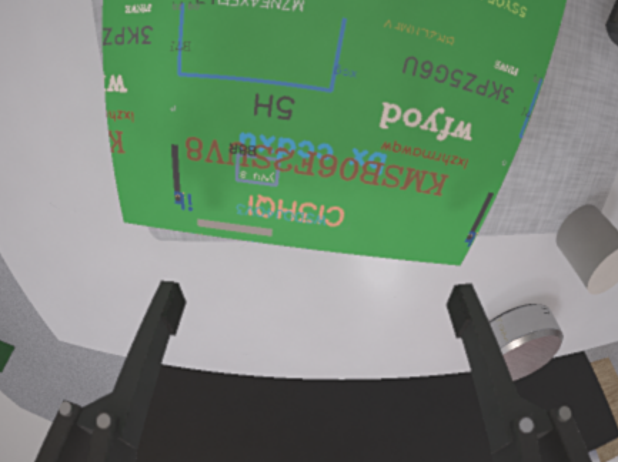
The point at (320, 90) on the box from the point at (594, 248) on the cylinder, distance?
186 mm
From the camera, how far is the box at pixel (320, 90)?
117 mm
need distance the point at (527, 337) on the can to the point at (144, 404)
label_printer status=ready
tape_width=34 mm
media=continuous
256 mm
